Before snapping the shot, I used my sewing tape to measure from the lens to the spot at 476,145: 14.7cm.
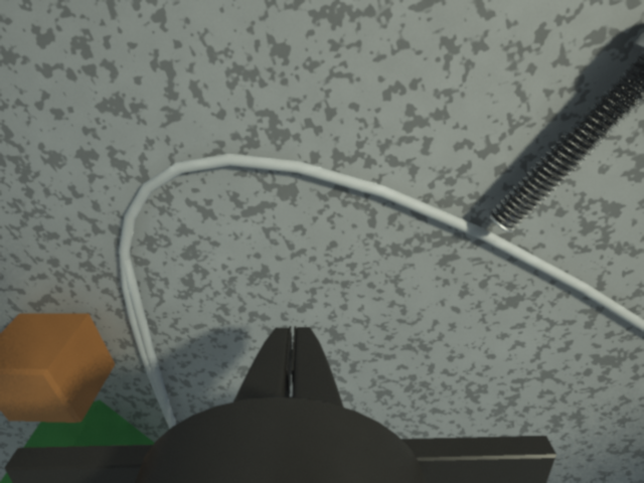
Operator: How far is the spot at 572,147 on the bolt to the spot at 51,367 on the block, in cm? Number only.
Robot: 21
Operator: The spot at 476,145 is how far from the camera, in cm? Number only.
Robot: 14.7
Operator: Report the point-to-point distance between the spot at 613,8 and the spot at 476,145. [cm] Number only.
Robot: 5
